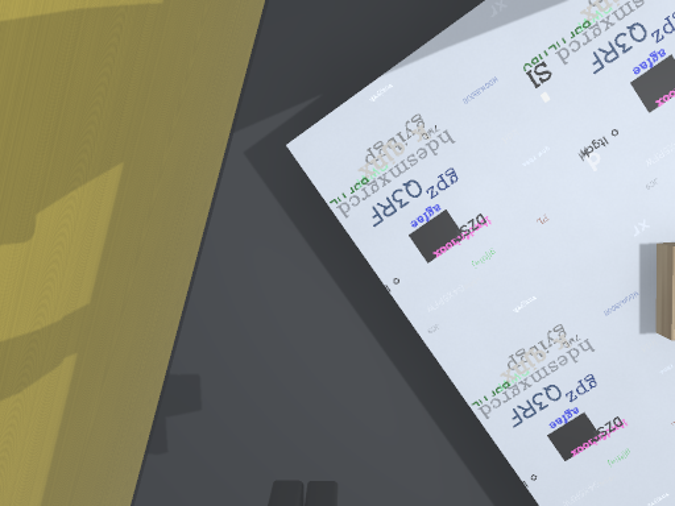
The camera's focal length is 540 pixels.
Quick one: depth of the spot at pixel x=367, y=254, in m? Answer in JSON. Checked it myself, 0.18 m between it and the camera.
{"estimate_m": 0.18}
